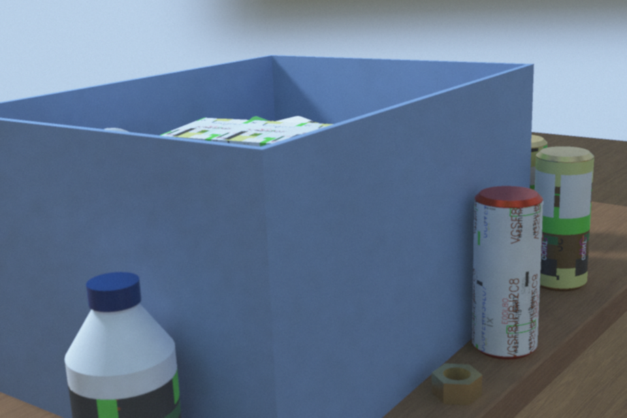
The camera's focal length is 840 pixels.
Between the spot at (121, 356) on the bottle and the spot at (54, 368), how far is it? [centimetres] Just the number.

16.8

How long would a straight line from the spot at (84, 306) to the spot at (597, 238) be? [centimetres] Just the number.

62.4

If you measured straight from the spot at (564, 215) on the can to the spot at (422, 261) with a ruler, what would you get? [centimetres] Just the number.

22.9

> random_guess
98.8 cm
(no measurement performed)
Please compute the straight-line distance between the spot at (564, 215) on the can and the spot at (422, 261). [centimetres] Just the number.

22.9

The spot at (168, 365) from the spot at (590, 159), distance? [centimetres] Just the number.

47.4

